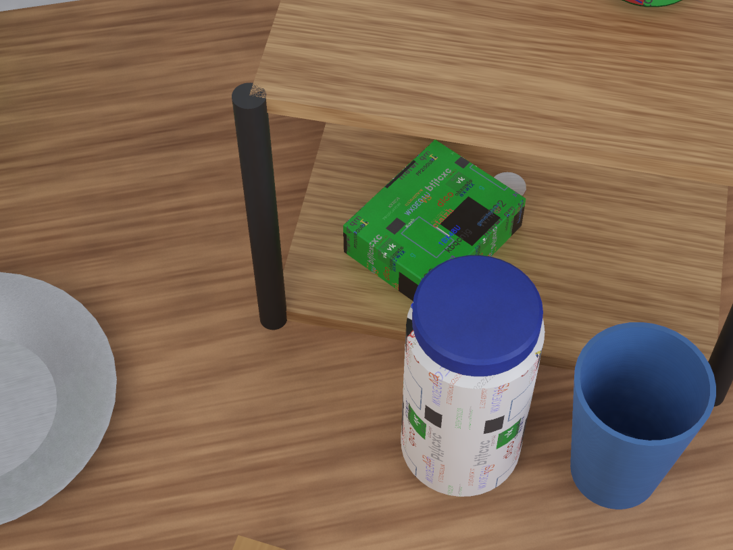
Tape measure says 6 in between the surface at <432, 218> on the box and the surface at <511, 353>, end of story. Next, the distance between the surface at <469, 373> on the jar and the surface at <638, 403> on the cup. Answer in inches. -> 4.7
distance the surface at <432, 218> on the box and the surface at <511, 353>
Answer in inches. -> 6
